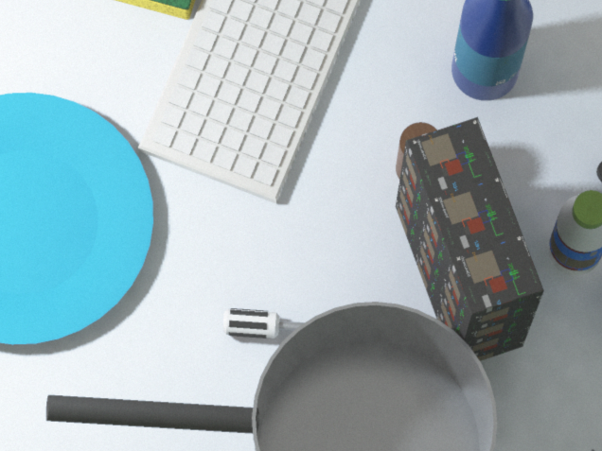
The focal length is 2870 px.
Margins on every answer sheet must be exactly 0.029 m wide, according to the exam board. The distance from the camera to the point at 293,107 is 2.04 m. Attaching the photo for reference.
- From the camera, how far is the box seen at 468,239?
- 1.86 m.
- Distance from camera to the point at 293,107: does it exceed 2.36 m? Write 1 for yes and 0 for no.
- 0
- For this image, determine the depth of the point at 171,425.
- 1.89 m.
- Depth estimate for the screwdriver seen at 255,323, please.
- 1.99 m.
